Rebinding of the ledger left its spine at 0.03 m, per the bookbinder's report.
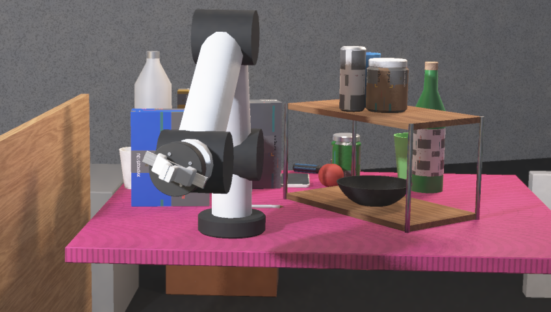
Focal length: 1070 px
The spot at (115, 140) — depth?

5.77 m

